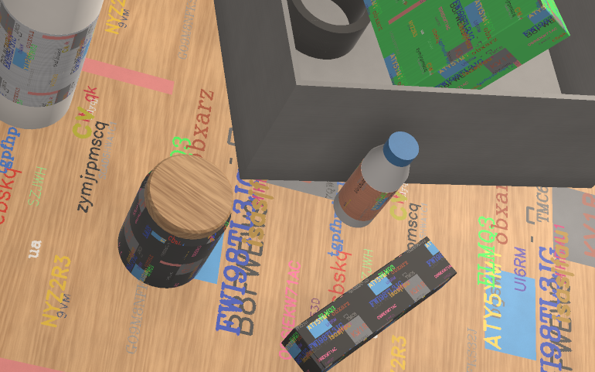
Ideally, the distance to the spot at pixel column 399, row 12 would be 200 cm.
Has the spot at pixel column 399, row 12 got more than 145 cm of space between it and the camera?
No
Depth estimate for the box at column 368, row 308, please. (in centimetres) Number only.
112
